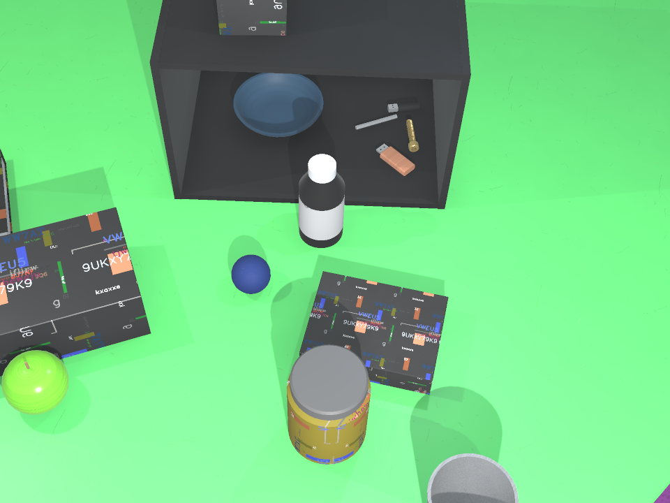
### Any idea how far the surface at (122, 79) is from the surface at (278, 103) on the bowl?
Roughly 21.1 centimeters.

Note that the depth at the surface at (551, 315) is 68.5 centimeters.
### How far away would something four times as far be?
That would be 274 centimeters.

